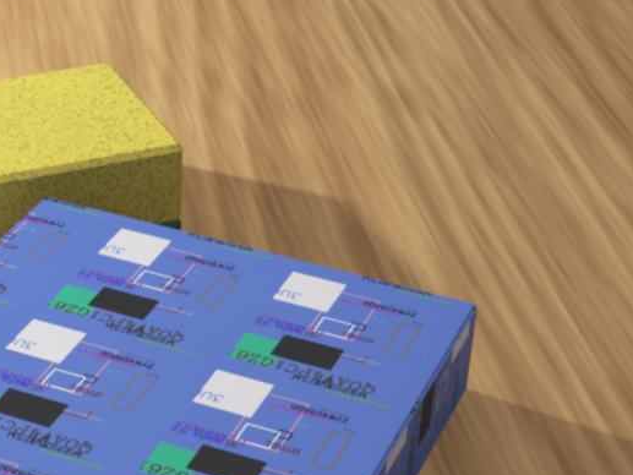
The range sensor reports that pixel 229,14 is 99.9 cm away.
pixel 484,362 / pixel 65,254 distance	17.3 cm.
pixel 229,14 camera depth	99.9 cm.
